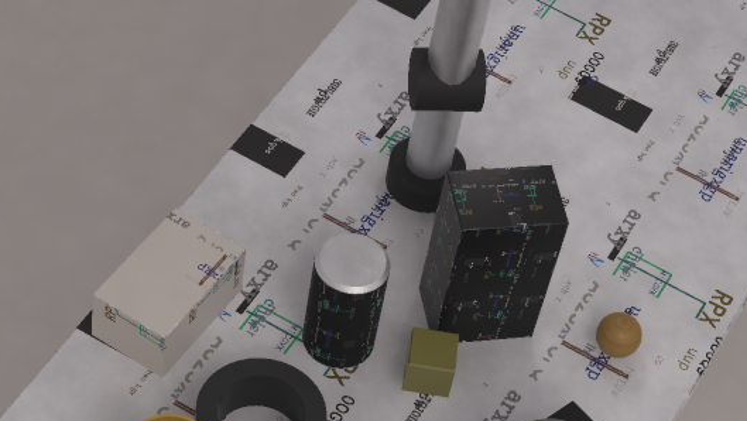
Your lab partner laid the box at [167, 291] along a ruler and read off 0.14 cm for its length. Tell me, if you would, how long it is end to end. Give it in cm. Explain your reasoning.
0.14 cm can't be right, so I'll go by the picture.
Distance ~ 175.1 cm
Edges: (116, 348), (219, 233)
Size in the image = sqrt((219 - 116)**2 + (348 - 233)**2) = 154 px
Focal length ~ 1960 px
Physical size = distance * size in the image / focal length = 175.1 * 154 / 1960 = 13.8 cm
